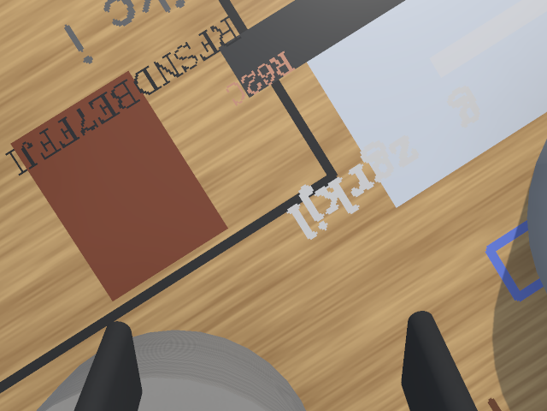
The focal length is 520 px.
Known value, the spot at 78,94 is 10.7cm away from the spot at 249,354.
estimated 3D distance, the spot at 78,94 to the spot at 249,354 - 10.7cm
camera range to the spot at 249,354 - 17.9cm
